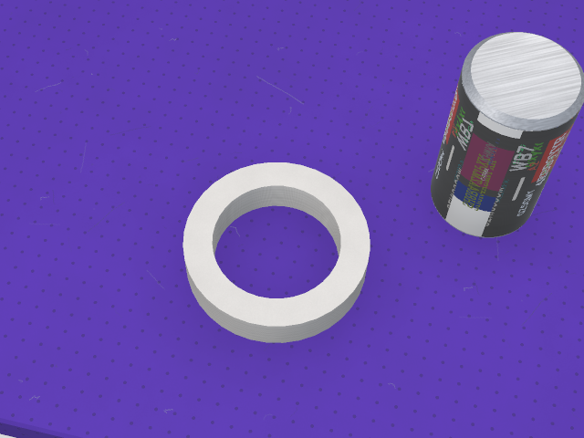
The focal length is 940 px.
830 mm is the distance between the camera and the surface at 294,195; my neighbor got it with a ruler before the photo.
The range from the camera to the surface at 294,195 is 830 mm.
